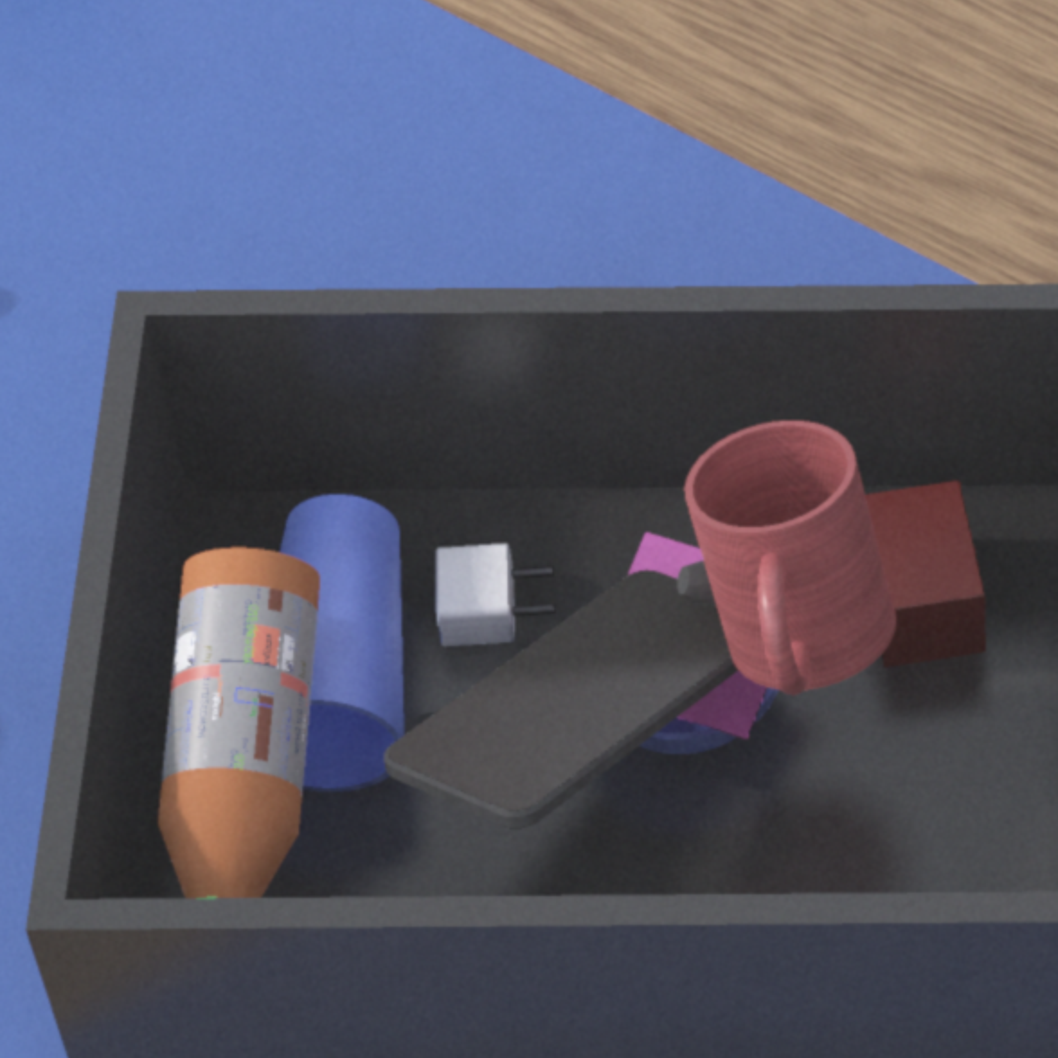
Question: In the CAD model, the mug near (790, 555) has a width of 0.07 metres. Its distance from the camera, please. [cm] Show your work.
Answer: Physical size ≈ 7.0 cm, as given
Endpoints: (710, 578), (873, 533)
Size in pixels = √((873 − 710)² + (578 − 533)²) = 169 px
Focal length ≈ 4570 px
Distance from the camera = focal length × physical size / size in pixels = 4570 × 7.0 / 169 = 189.3 cm
